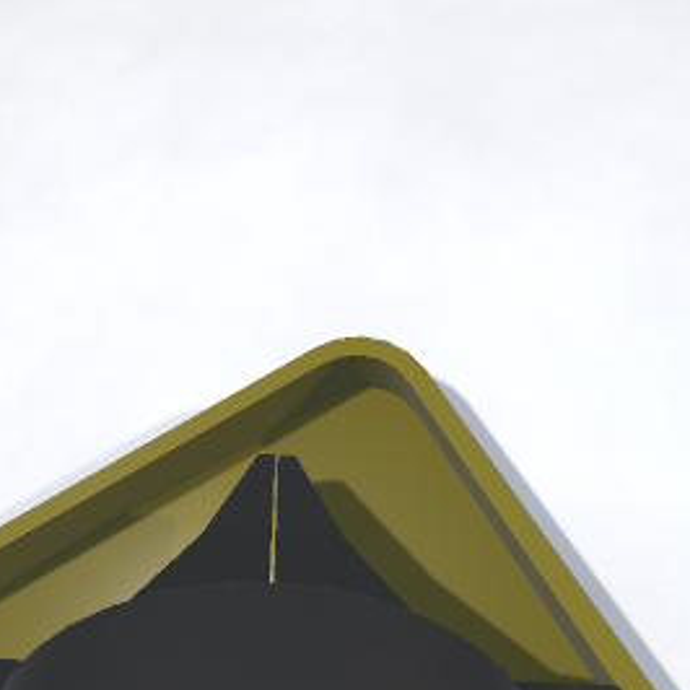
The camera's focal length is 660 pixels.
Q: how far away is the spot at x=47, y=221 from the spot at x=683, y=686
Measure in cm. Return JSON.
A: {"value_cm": 20.5}
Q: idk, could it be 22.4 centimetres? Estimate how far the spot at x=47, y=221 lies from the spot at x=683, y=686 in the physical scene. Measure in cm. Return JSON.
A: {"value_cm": 20.5}
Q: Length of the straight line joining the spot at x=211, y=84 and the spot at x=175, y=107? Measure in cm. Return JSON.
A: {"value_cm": 1.6}
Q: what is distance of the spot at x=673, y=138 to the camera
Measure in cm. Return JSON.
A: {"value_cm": 18.5}
